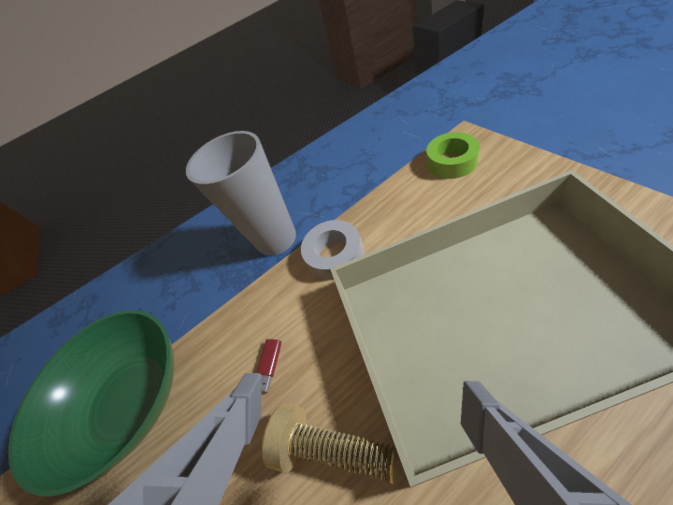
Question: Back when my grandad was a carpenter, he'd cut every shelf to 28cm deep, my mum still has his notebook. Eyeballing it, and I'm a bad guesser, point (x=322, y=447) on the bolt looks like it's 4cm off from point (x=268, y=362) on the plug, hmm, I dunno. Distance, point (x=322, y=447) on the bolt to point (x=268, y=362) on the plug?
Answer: ~8cm.

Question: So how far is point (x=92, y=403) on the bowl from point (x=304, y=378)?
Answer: ~19cm.

